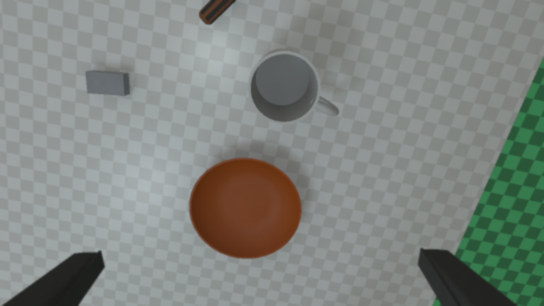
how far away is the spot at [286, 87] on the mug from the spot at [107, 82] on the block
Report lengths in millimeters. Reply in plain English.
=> Roughly 234 mm in a straight line.
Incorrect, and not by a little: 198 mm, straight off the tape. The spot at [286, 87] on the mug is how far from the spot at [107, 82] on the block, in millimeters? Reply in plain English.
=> I'll go with the given 198 mm.
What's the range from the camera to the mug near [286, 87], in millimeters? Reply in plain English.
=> Depth: 387 mm.
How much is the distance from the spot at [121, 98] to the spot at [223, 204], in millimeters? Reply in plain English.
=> It comes to 175 mm.
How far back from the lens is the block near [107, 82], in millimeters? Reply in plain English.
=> That's 376 mm.
